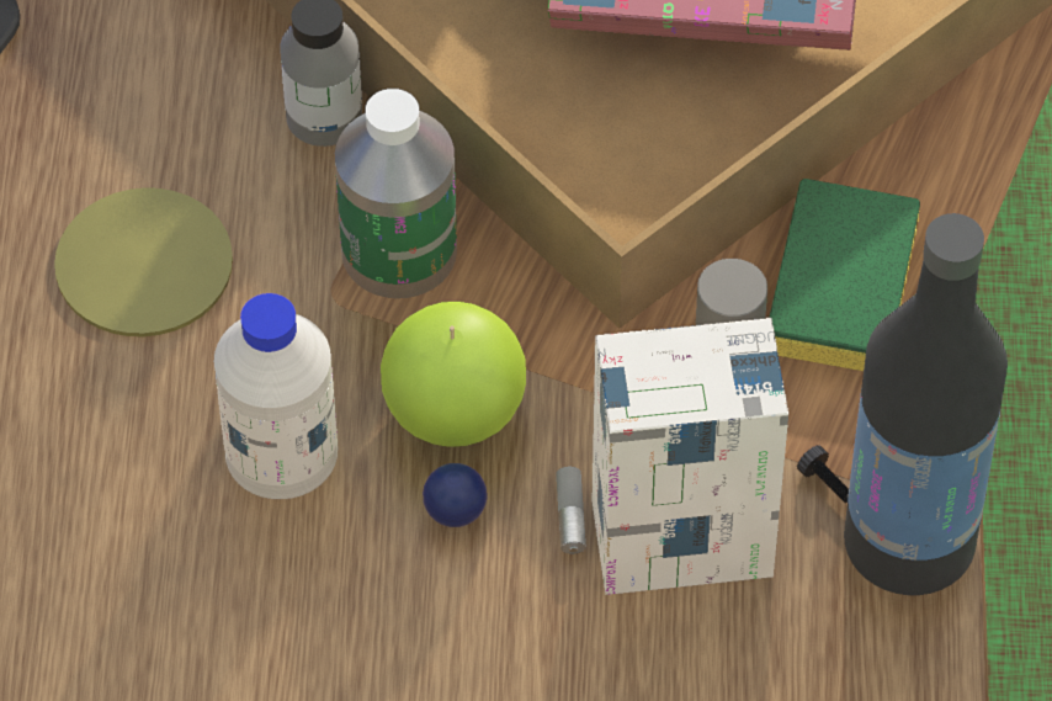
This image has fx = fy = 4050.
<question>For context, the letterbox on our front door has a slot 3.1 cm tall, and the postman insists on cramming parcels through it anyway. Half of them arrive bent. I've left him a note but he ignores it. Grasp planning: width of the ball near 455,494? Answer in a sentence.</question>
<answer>I'd put it at 4 cm.</answer>
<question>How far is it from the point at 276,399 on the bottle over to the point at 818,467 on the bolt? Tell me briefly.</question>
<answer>About 32 cm.</answer>
